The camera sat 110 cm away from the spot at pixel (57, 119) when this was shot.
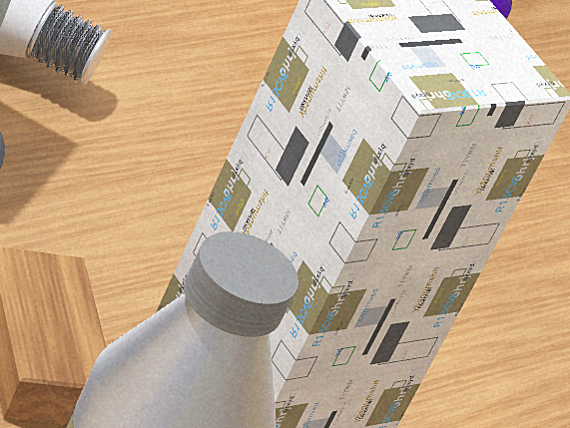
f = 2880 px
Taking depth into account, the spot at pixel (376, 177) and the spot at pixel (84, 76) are 27.3 cm apart.
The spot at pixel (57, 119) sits 110 cm from the camera.
